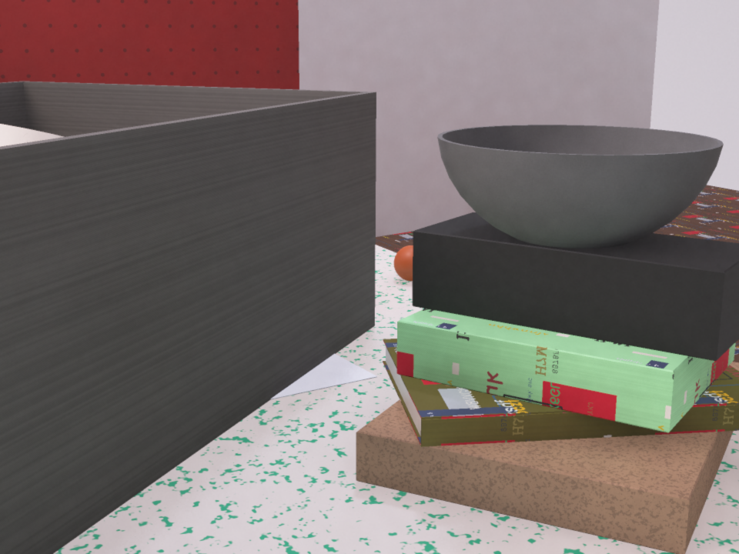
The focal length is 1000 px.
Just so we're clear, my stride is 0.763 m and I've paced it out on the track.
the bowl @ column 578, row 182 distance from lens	0.57 m
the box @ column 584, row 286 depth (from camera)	0.617 m
